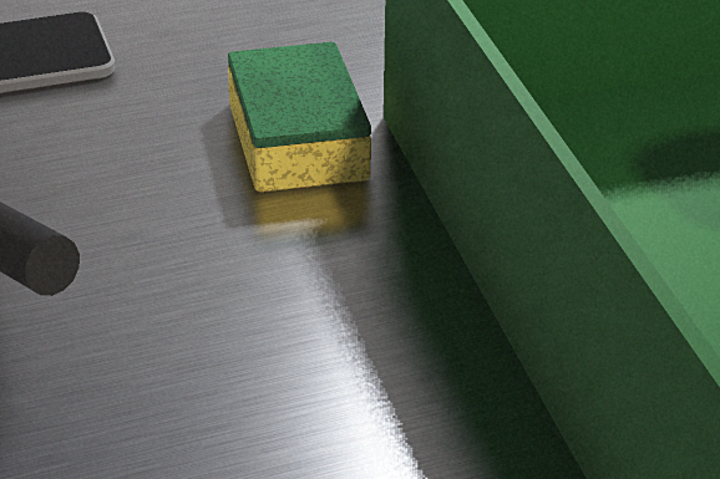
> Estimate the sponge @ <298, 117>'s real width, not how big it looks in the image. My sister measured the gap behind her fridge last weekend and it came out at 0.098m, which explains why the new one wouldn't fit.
0.068m.
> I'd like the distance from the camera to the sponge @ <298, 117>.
0.875m.
